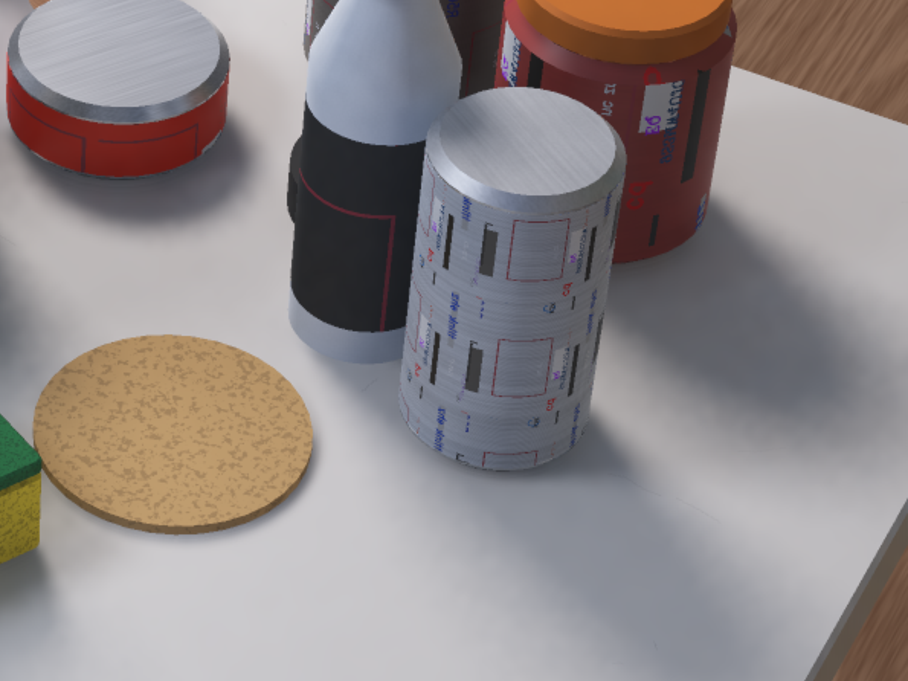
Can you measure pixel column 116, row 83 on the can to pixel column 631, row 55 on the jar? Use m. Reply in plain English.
Straight-line distance, pixel column 116, row 83 on the can to pixel column 631, row 55 on the jar: 0.2 m.
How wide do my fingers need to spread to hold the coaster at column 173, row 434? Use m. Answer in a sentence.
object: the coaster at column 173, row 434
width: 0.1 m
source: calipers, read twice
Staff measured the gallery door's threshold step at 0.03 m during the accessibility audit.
In reality, the coaster at column 173, row 434 is 0.1 m wide.
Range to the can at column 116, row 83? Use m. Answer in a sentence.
The range from the camera to the can at column 116, row 83 is 1.41 m.
